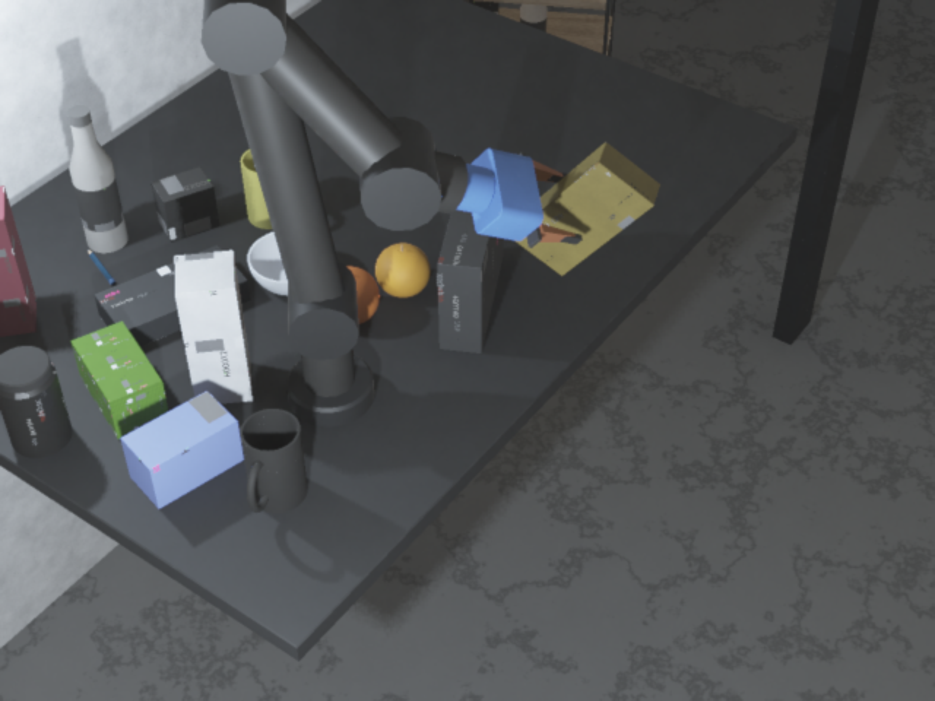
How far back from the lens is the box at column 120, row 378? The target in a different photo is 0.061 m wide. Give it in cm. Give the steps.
True size ~ 8.9 cm
Edge pixels: (90, 394), (147, 360)
Size in pixels = sqrt((147 - 90)**2 + (394 - 360)**2) = 66 px
Focal length ~ 1470 px
Distance from the camera = focal length * true size / size in pixels = 1470 * 8.9 / 66 = 198.2 cm
